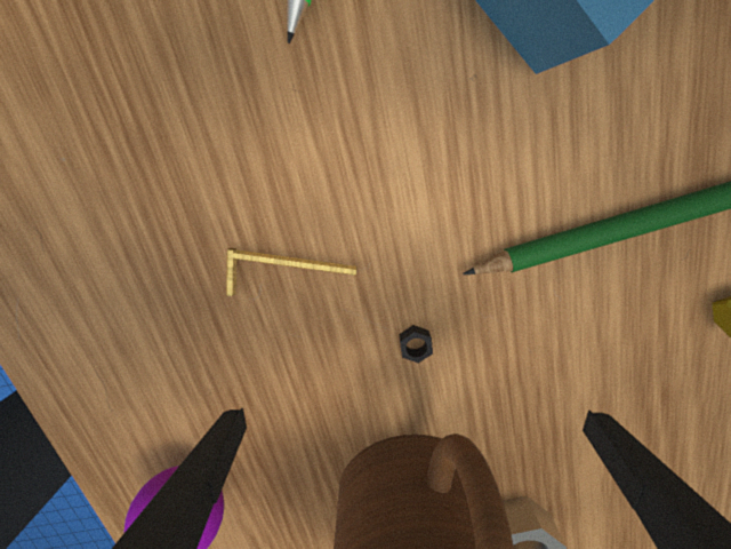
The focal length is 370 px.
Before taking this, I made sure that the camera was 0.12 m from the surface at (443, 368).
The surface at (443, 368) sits 0.12 m from the camera.
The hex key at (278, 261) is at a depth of 0.106 m.
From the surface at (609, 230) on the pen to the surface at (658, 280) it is 0.028 m.
